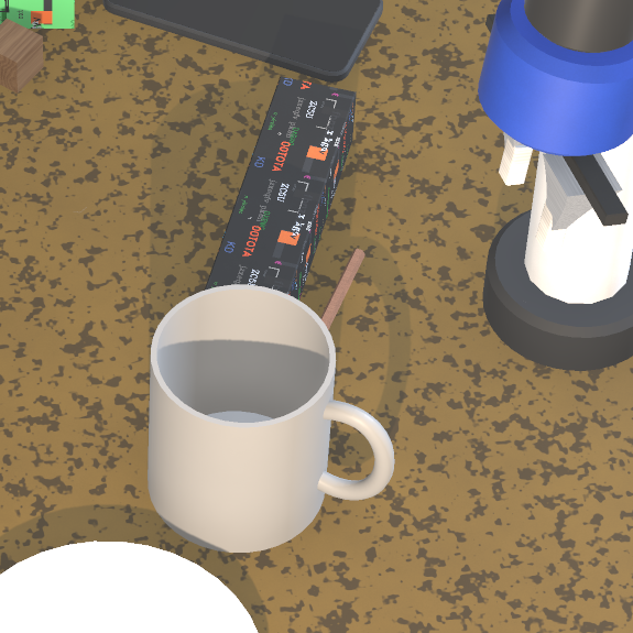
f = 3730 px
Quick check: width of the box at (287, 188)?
Around 0.05 metres across.
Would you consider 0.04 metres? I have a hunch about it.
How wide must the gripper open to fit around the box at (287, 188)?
Maybe 0.05 metres.
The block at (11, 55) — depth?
About 2.08 metres from the camera.
